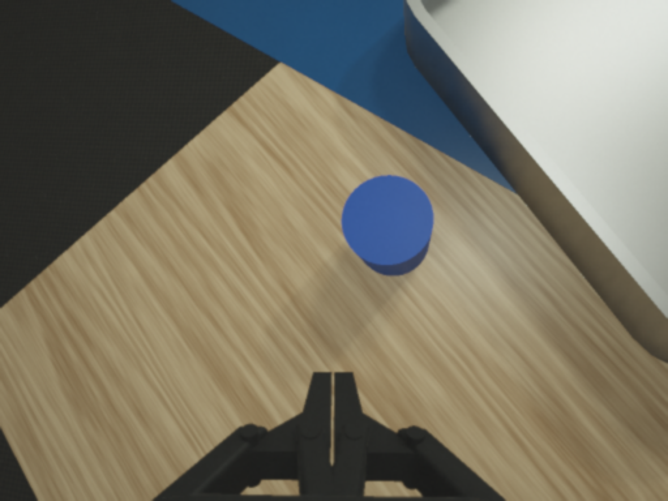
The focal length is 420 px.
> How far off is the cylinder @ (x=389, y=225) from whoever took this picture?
21.6 centimetres
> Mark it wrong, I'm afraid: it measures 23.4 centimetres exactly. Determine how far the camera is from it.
23.4 centimetres
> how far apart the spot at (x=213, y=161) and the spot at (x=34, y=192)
155.6 centimetres
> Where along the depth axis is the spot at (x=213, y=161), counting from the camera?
33.9 centimetres
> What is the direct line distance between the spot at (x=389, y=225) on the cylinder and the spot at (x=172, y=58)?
156.2 centimetres
